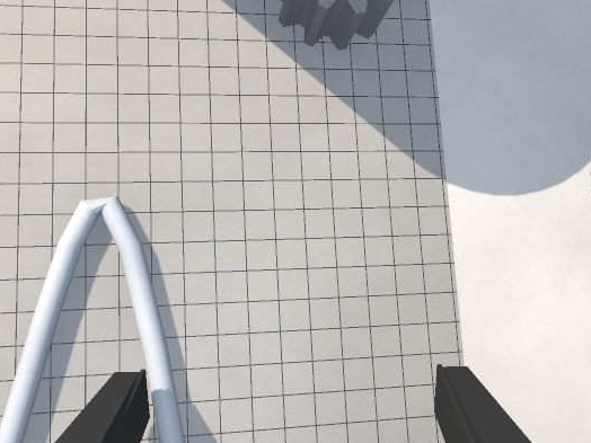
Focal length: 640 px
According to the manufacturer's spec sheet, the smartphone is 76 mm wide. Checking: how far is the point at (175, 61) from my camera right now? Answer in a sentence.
It's roughly 194 mm from the lens.
